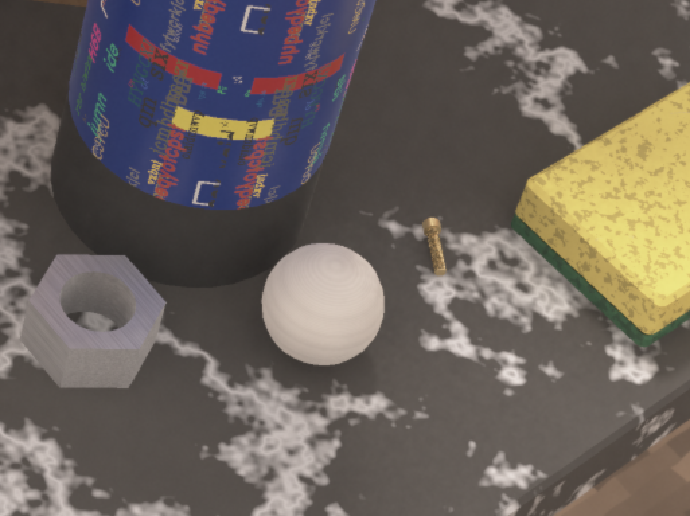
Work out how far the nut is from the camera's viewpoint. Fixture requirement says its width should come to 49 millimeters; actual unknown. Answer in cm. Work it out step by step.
Actual size ≈ 4.1 cm
Opposite edges: (36, 289), (147, 352)
Apparent size = sqrt((147 - 36)^2 + (352 - 289)^2) = 128 px
Focal length ≈ 3340 px
Distance from the camera = focal length * actual size / apparent size = 3340 * 4.1 / 128 = 107.0 cm
